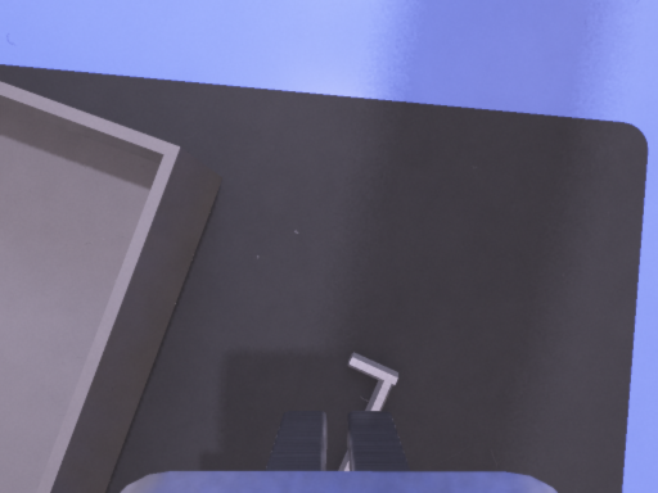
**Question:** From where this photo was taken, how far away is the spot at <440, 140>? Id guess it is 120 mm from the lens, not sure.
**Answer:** around 163 mm

